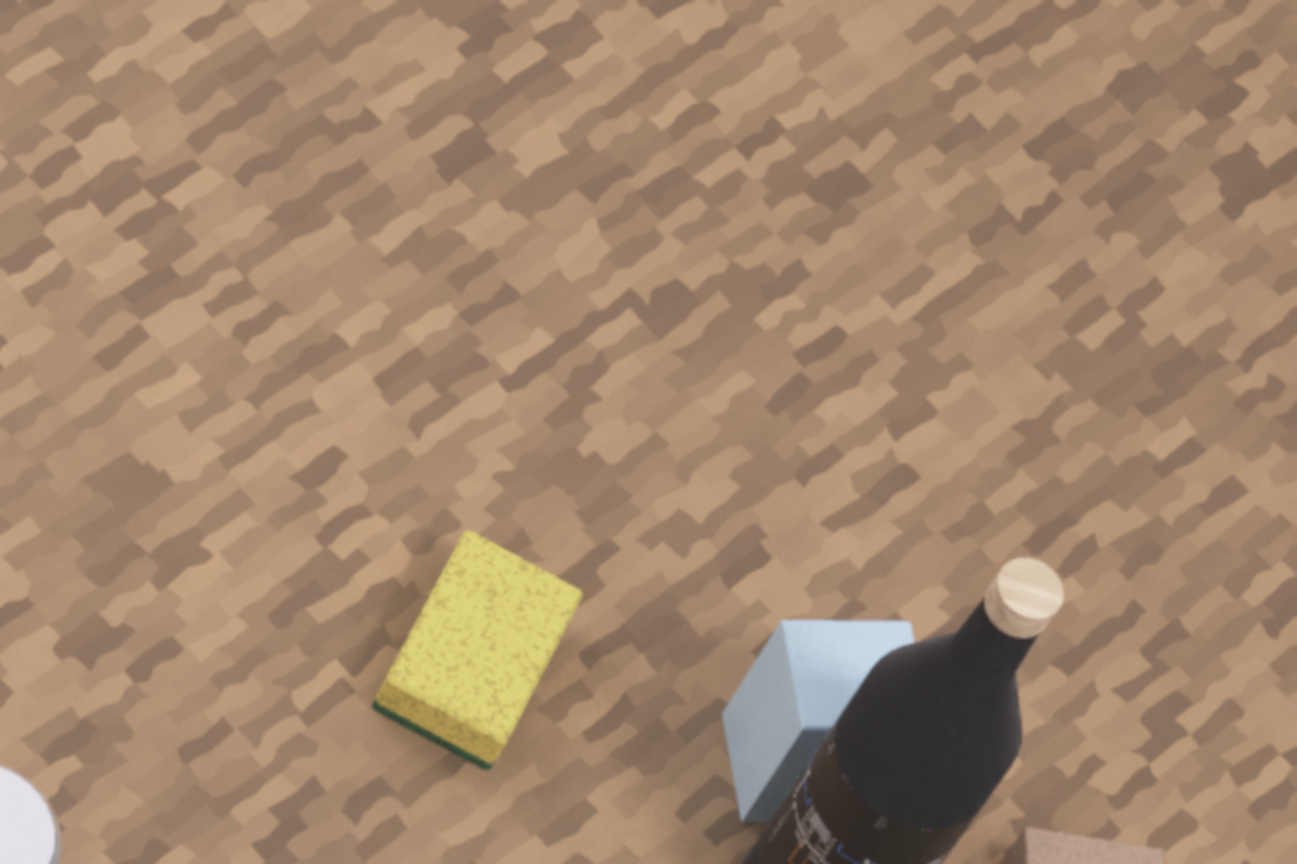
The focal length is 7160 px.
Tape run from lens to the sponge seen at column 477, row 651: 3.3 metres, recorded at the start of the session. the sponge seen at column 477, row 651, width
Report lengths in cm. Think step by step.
Distance from the camera = 330.0 cm (given)
Edges: (419, 619), (536, 682)
Size in pixels = √((536 − 419)² + (682 − 619)²) = 133 px
Real size = distance from the camera × size in pixels / focal length = 330.0 × 133 / 7160 = 6.1 cm
